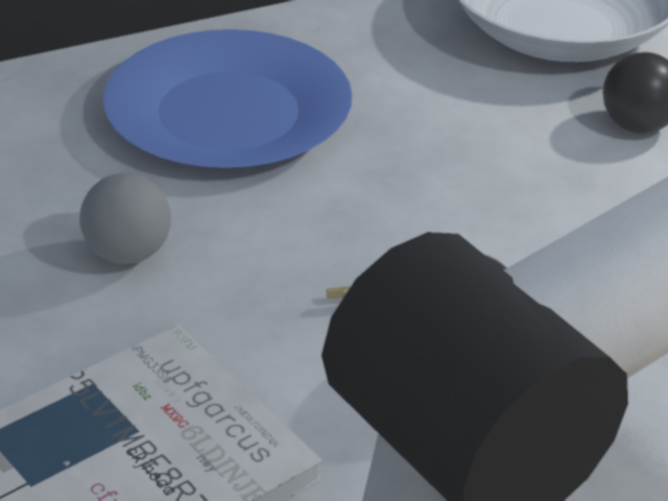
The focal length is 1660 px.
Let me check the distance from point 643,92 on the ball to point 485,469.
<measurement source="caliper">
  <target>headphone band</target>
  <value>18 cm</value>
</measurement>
About 76 cm
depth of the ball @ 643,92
About 113 cm
